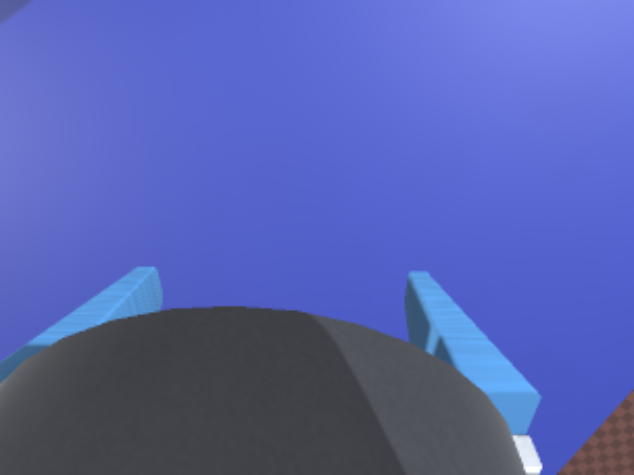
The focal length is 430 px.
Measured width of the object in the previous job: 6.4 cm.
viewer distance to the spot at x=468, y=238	21.5 cm
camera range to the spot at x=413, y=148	20.6 cm
